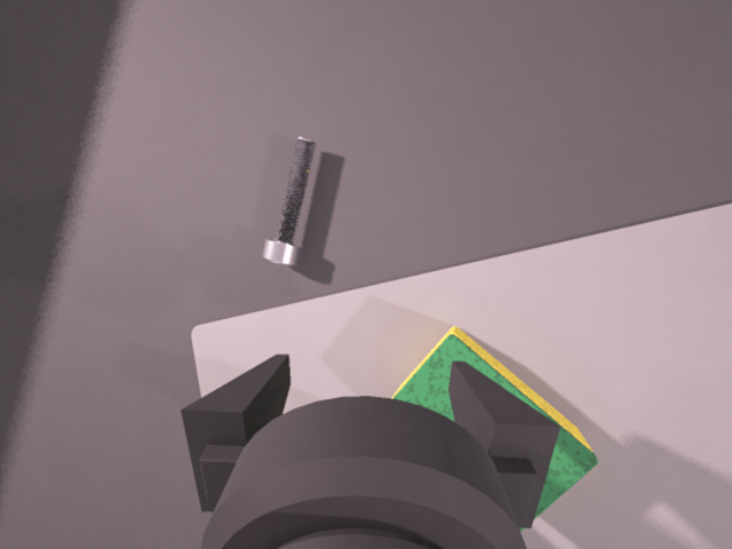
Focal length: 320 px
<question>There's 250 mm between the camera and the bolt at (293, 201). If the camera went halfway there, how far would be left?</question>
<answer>125 mm.</answer>
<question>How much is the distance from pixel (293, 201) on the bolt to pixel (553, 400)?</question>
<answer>About 227 mm.</answer>
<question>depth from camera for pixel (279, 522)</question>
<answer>About 66 mm.</answer>
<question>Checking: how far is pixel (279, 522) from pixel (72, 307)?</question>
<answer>About 433 mm.</answer>
